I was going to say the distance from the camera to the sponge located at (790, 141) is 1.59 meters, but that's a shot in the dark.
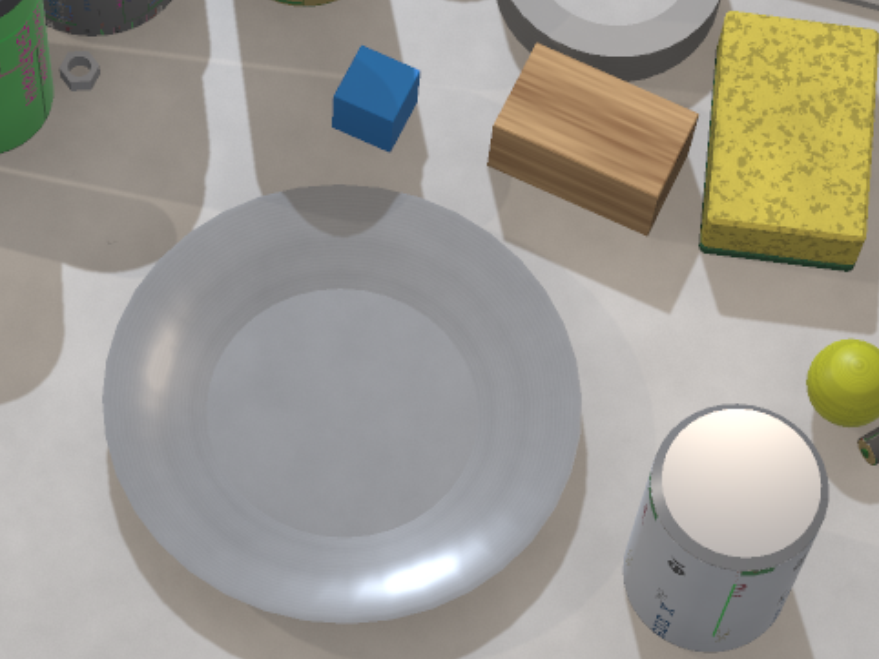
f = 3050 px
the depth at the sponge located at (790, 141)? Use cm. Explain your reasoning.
Physical size: about 11.7 cm
Opposite edges: (780, 261), (802, 20)
Size in the image = sqrt((802 - 780)^2 + (261 - 20)^2) = 242 px
Distance from the camera = focal length * physical size / size in the image = 3050 * 11.7 / 242 = 147.5 cm
